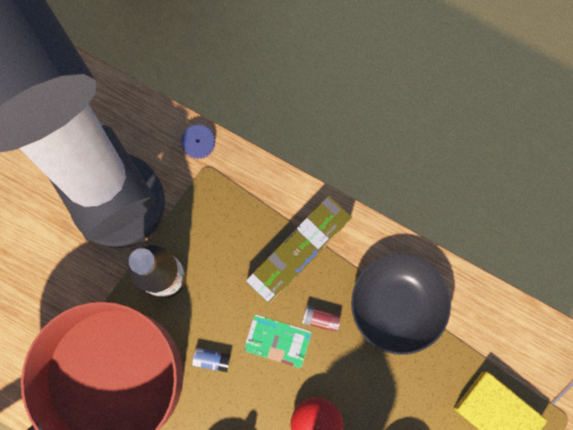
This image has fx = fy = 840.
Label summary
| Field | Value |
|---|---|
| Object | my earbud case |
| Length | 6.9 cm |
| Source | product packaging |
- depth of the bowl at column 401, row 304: 121.7 cm.
